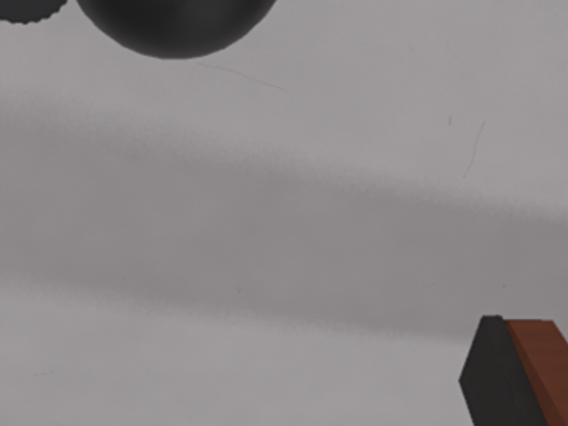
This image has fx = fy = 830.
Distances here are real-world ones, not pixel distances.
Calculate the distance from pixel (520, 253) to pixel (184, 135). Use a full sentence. A string stretched from pixel (520, 253) to pixel (184, 135) would measure 10.7 centimeters.
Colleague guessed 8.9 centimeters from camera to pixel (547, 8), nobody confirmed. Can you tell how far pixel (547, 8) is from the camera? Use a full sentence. Relative to the camera, pixel (547, 8) sits at a depth of 19.8 centimeters.
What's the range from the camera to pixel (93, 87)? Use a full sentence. The scene depth at pixel (93, 87) is 19.6 centimeters.
